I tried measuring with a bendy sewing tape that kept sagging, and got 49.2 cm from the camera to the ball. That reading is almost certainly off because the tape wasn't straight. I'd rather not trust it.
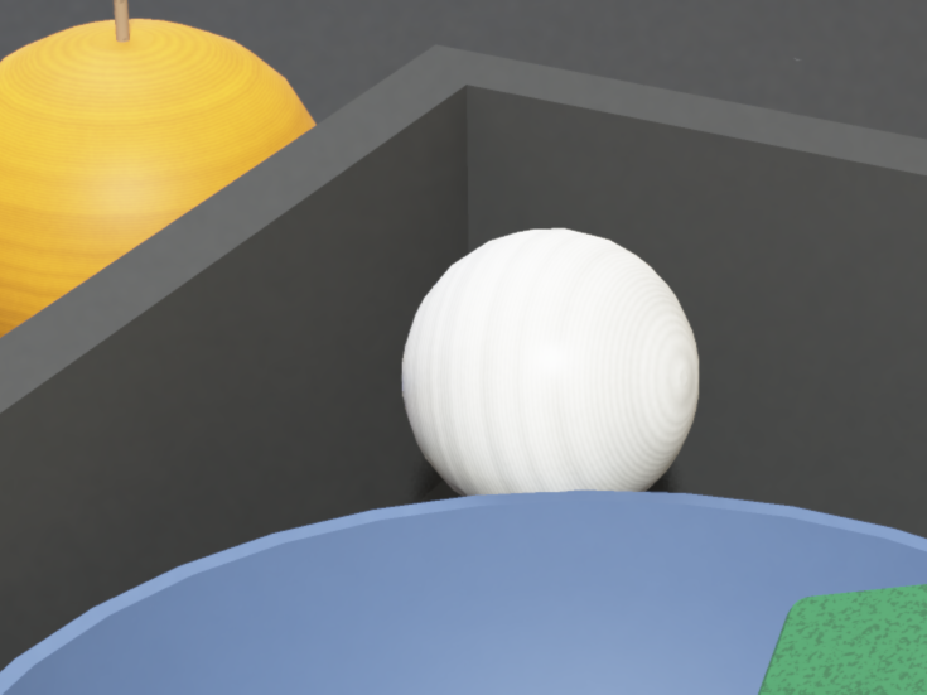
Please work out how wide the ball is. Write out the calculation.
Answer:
Depth ~ 45.1 cm
Opposite edges: (403, 366), (698, 357)
Apparent size = sqrt((698 - 403)**2 + (366 - 357)**2) = 295 px
Focal length ~ 3170 px
Physical size = depth * apparent size / focal length = 45.1 * 295 / 3170 = 4.2 cm
